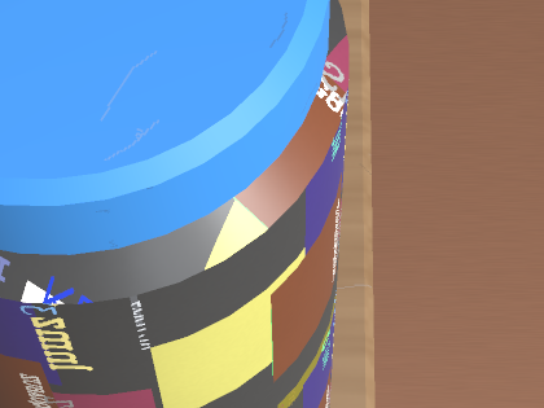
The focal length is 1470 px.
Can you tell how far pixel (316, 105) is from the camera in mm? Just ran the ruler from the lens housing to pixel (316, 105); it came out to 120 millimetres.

No need to estimate: it's 120 millimetres.

